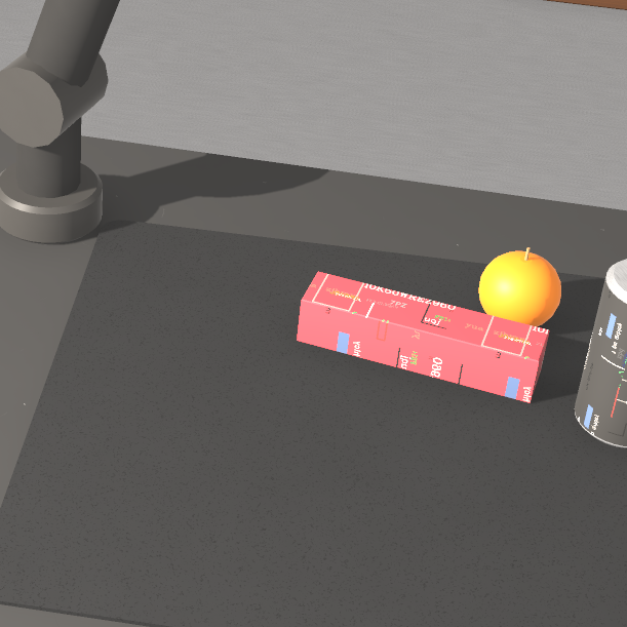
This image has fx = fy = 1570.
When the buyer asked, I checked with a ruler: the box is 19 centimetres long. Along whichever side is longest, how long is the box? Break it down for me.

Real size: about 19.0 cm (given)
So the length is 19.0 cm.
